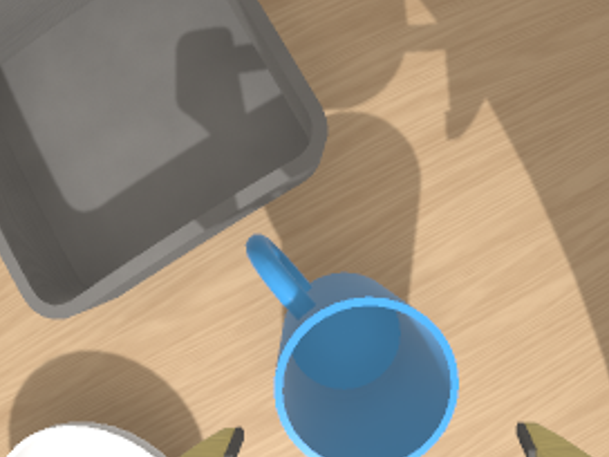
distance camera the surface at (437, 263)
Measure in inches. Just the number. 12.1
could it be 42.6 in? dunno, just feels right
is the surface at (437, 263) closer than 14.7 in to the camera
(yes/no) yes
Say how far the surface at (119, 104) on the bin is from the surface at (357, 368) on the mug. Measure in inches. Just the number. 7.7
